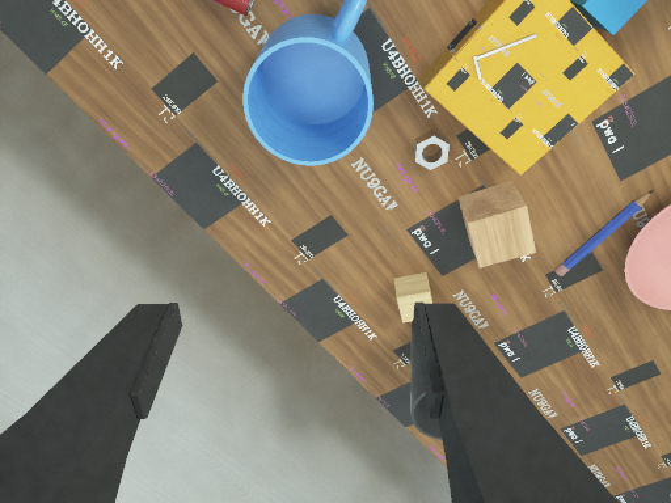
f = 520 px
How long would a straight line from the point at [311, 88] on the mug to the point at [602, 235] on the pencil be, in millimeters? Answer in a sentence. The distance from the point at [311, 88] on the mug to the point at [602, 235] on the pencil is 286 mm.
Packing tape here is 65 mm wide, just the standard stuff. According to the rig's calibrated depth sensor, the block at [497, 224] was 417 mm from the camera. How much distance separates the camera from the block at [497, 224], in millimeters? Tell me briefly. The block at [497, 224] is at a depth of 417 mm.
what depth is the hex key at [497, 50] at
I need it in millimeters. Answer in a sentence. The hex key at [497, 50] is at a depth of 356 mm.
